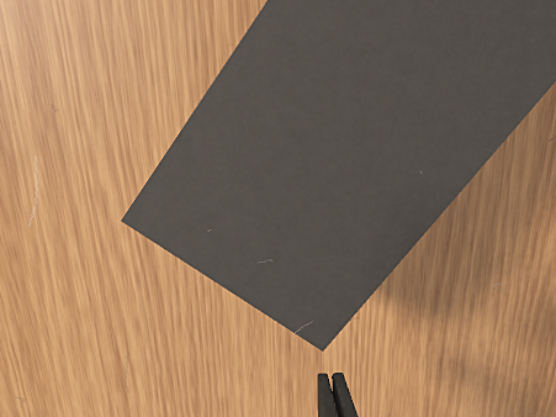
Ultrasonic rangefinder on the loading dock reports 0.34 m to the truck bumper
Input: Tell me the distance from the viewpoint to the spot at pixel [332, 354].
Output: 0.157 m
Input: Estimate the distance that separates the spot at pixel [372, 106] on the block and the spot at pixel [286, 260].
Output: 0.032 m
